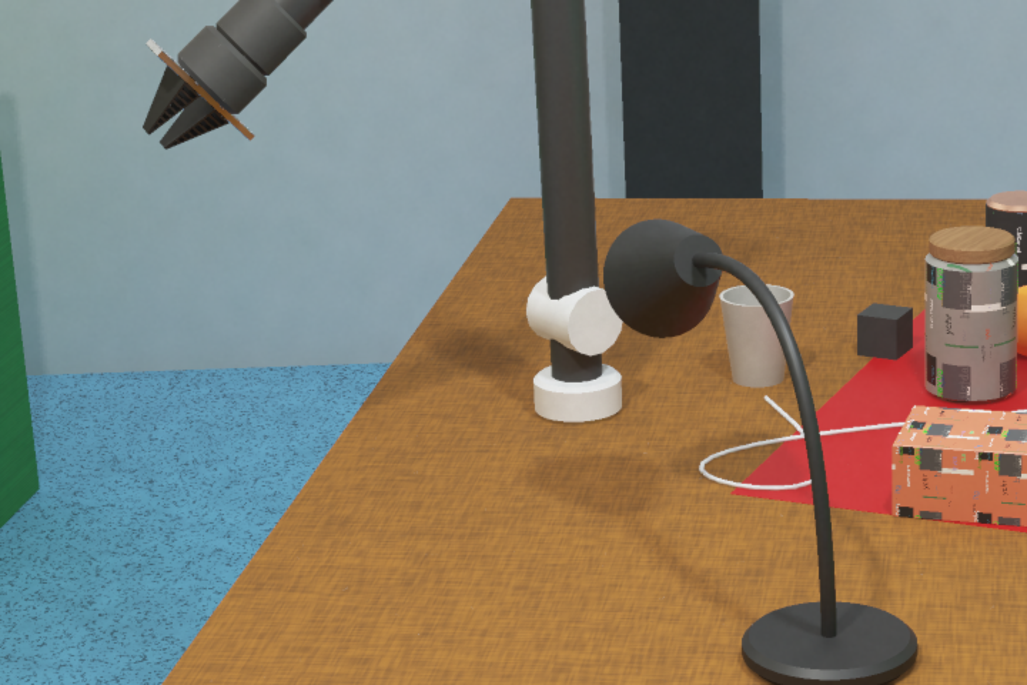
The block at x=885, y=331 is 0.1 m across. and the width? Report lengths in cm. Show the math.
Actual span ≈ 10.0 cm, as given
So the width is 10.0 cm.
